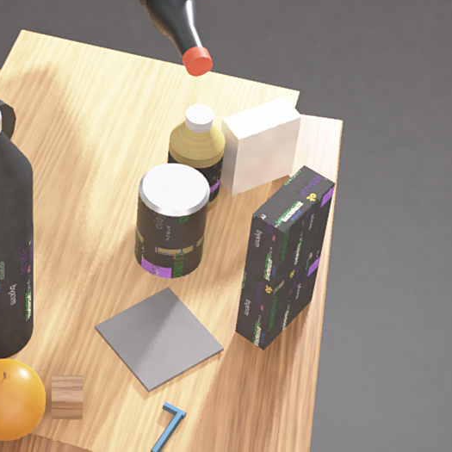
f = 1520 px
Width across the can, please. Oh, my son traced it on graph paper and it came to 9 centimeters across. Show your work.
True span = 9.0 cm (as stated)
So the width is 9.0 cm.
